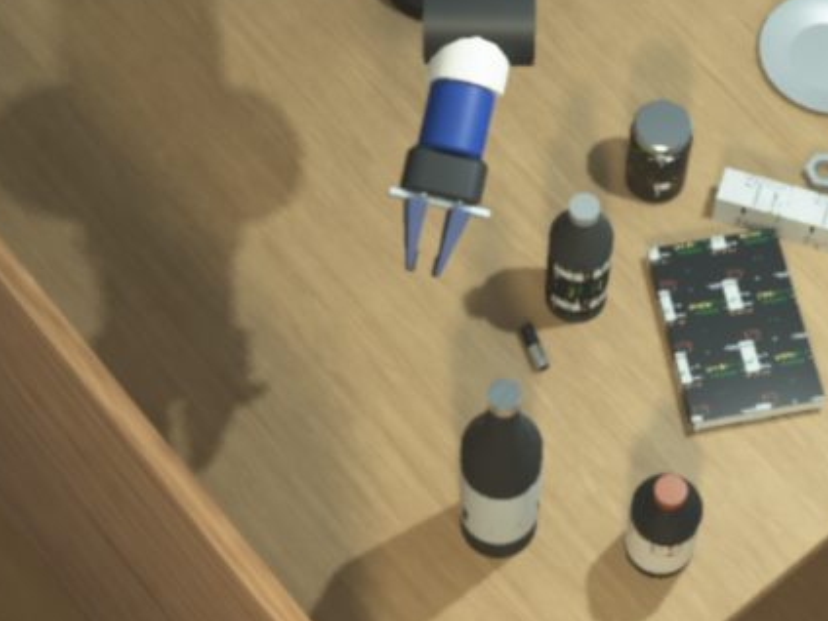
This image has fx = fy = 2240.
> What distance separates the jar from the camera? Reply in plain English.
The jar has a depth from the camera of 7.6 feet.
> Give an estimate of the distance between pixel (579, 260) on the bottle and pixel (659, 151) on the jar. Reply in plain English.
A straight line from pixel (579, 260) on the bottle to pixel (659, 151) on the jar would be 0.6 feet long.
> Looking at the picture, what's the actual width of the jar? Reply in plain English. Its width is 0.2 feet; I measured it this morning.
Width-wise, the jar comes in at 0.2 feet.
